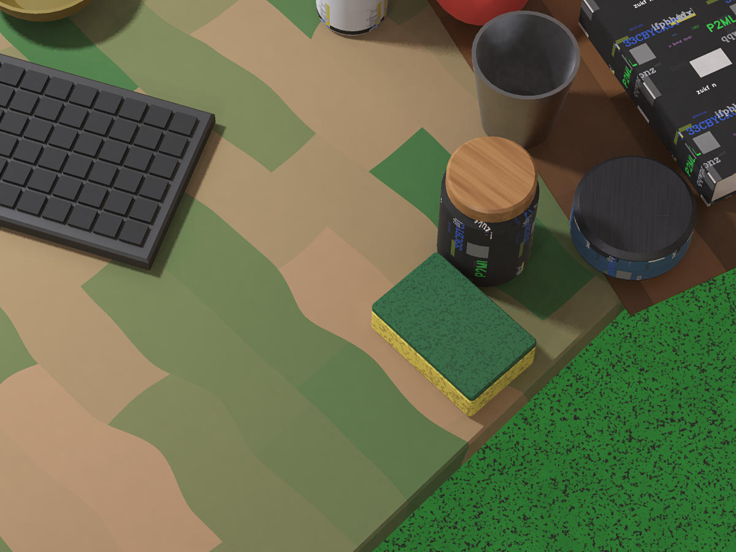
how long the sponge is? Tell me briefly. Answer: Along its longest axis, the sponge measures 0.1 metres.
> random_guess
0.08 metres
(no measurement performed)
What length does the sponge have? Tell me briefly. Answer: The longest visible dimension of the sponge is 0.1 metres.
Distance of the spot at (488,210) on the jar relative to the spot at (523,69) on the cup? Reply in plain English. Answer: Straight-line distance, the spot at (523,69) on the cup to the spot at (488,210) on the jar: 0.18 metres.
